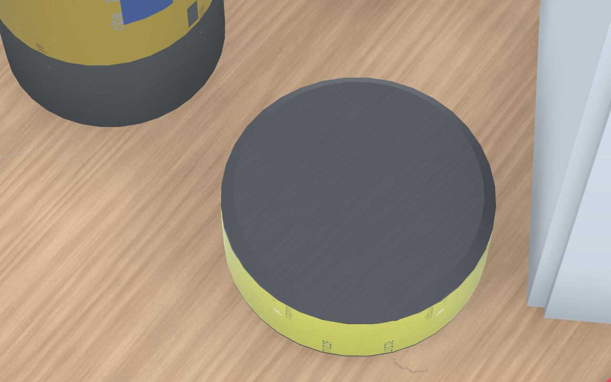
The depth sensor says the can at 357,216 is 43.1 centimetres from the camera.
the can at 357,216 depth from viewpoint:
43.1 centimetres
